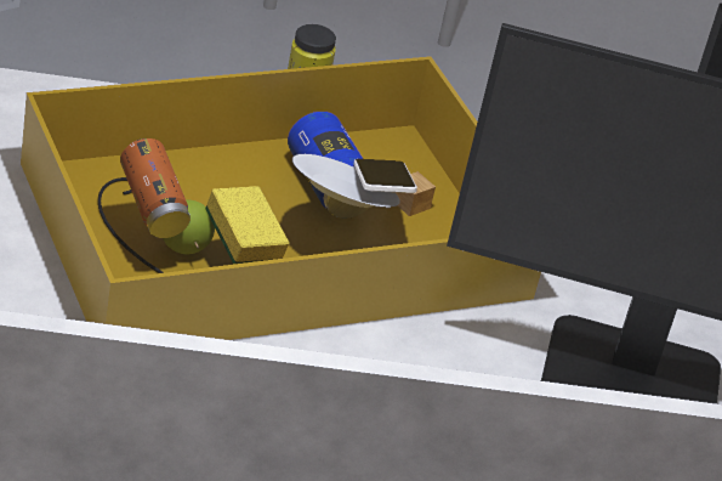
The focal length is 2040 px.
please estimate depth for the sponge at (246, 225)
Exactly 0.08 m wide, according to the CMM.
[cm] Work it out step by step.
True span ≈ 8.0 cm (from the question)
Opposite edges: (220, 237), (272, 211)
Apparent span = √((272 − 220)² + (237 − 211)²) = 58 px
Depth = focal length × true span / apparent span = 2040 × 8.0 / 58 = 281.4 cm
